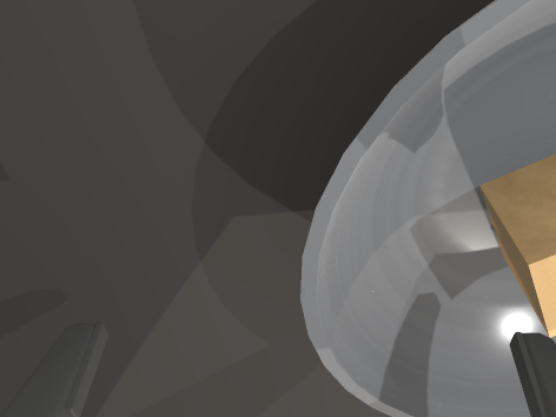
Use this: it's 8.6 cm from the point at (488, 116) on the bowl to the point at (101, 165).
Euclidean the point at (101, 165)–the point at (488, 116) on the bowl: 8.6 cm
